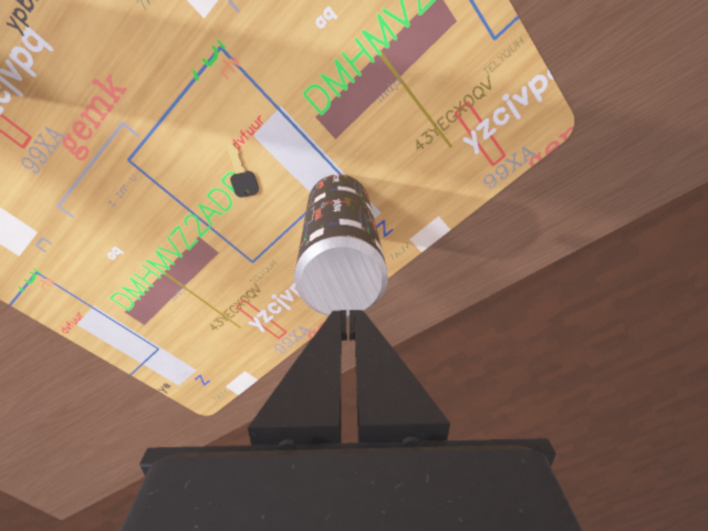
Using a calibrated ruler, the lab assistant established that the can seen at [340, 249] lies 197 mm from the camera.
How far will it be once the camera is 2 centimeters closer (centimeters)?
17.7 centimeters
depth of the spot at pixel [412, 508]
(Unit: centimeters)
8.4 centimeters
